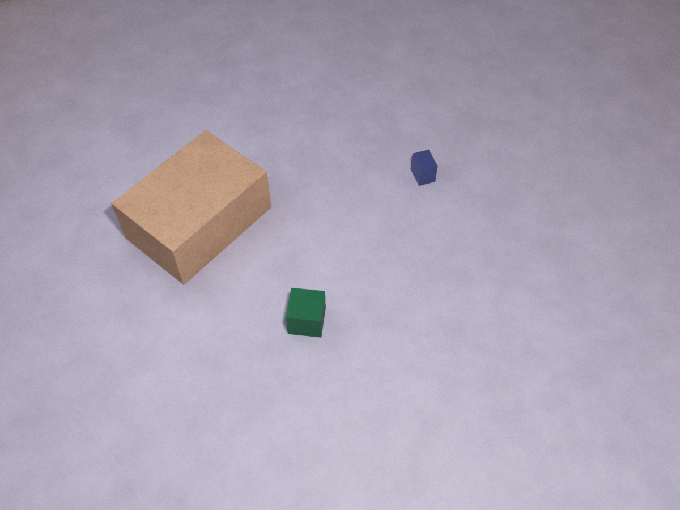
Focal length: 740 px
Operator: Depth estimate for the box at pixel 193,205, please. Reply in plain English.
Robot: 113 cm or so.
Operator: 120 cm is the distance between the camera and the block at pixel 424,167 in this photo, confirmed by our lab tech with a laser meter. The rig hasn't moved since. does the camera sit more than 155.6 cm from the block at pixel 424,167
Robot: no
